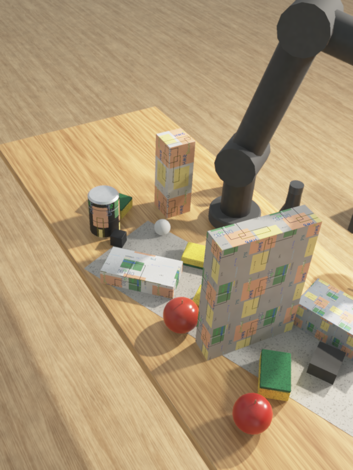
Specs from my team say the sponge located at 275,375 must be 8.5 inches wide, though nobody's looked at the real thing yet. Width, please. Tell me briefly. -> For the sponge located at 275,375, the width is 2.3 inches.
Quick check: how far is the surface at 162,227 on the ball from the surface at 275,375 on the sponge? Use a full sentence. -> The distance from the surface at 162,227 on the ball to the surface at 275,375 on the sponge is 18.5 inches.
